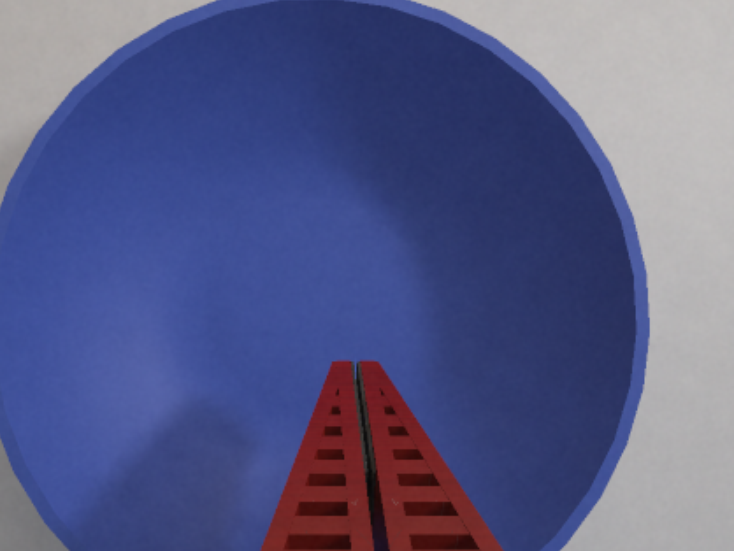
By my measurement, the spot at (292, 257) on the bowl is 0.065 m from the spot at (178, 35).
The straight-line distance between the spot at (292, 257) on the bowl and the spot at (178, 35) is 0.065 m.
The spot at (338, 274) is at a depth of 0.155 m.
